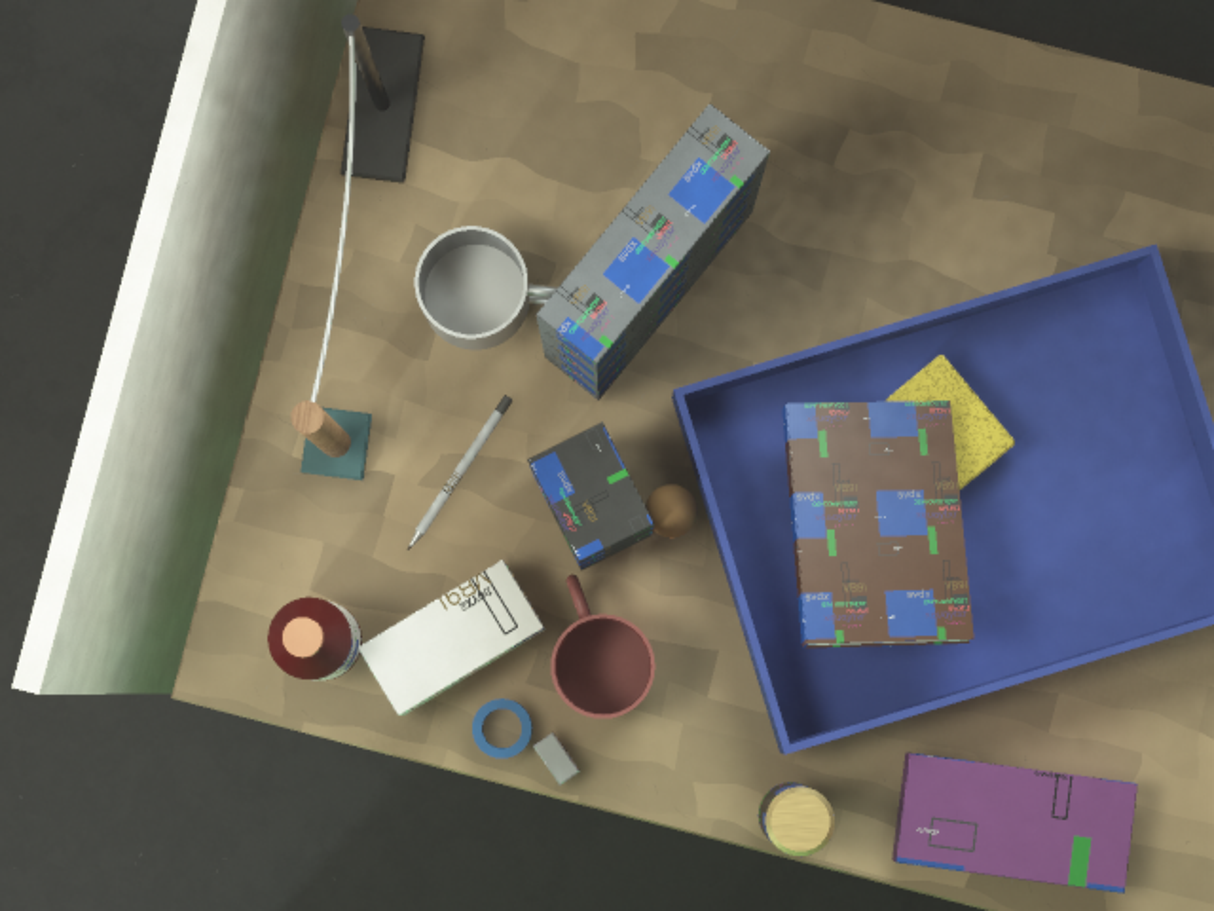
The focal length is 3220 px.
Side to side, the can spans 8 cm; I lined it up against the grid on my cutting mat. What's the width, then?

8 cm

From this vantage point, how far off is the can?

341 cm

